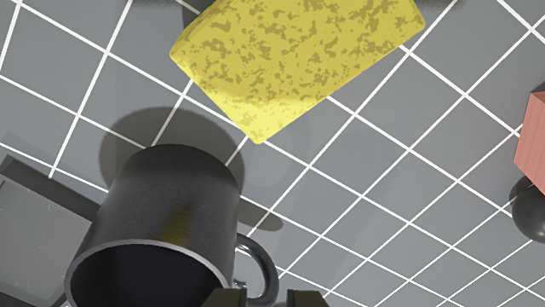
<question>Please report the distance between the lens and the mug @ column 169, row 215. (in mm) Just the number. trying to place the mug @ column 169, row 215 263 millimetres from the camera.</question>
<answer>196</answer>
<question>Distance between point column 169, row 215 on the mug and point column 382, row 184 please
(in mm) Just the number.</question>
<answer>148</answer>
